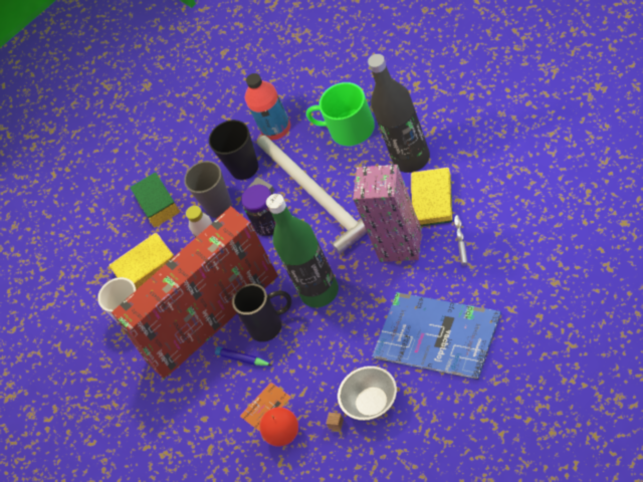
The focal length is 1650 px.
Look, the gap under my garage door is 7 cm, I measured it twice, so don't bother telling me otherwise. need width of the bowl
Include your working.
Distance from the camera: about 294.5 cm
Endpoints: (339, 393), (395, 393)
Size in pixels = 395 - 339 = 56 px
Real size = distance from the camera * size in pixels / focal length = 294.5 * 56 / 1650 = 10.0 cm
